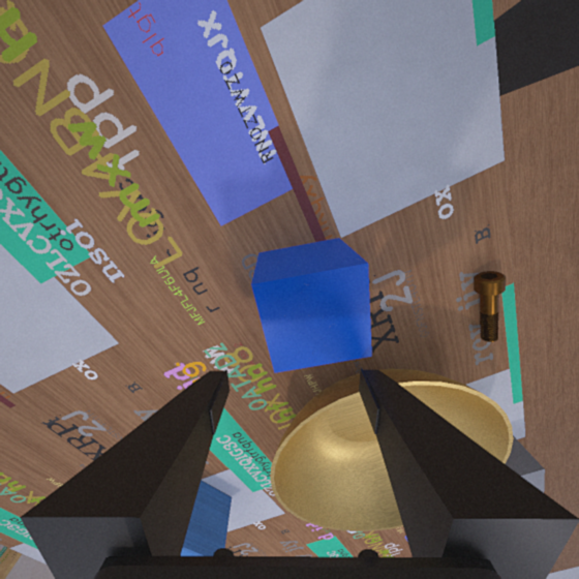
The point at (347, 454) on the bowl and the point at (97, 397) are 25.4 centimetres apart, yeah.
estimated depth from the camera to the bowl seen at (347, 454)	25.8 centimetres
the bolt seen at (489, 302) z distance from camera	18 centimetres
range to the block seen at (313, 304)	12.3 centimetres
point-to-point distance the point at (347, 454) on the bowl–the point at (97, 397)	25.4 centimetres
